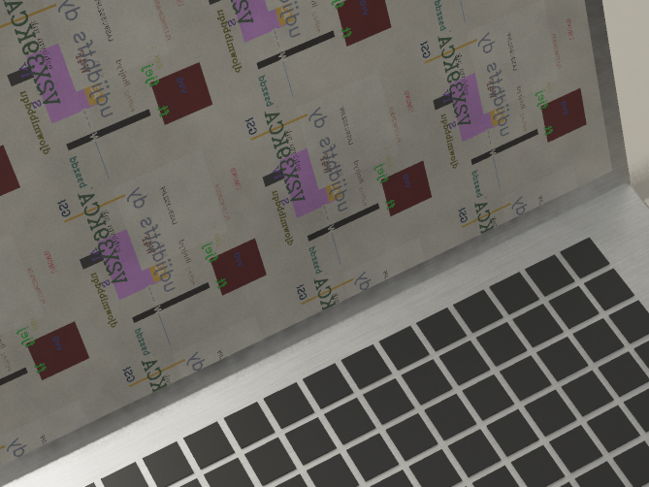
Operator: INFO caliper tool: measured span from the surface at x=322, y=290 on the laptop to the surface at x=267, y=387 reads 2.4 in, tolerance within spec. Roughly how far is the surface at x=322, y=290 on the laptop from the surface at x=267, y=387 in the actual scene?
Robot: 2.4 in
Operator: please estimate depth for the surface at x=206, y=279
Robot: about 30 in
